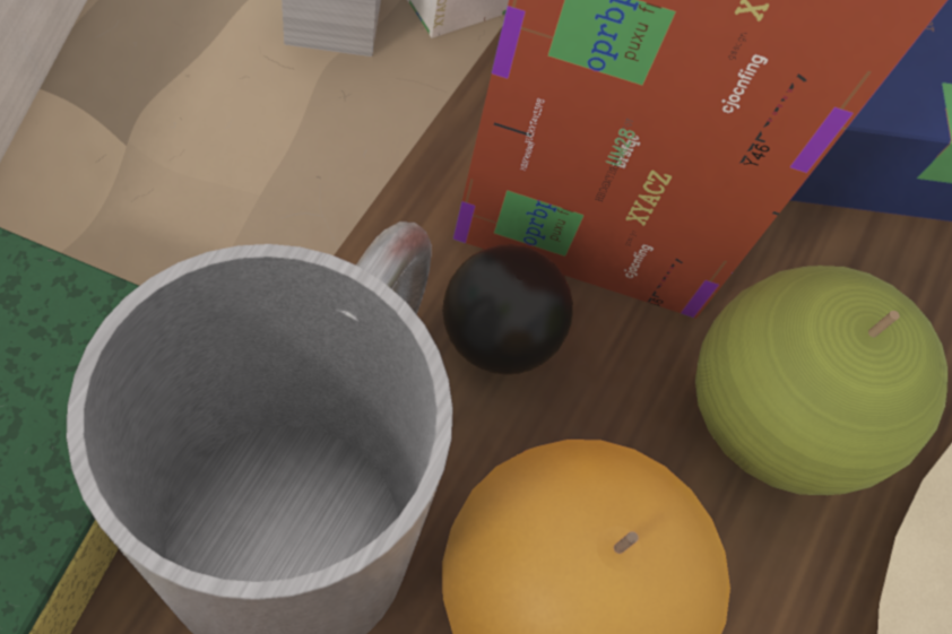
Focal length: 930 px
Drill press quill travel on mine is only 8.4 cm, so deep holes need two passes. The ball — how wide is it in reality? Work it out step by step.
Depth ≈ 27.5 cm
Opposite edges: (449, 338), (565, 280)
Span in pixels = √((565 - 449)² + (338 - 280)²) = 130 px
Physical span = depth × span in pixels / focal length = 27.5 × 130 / 930 = 3.8 cm
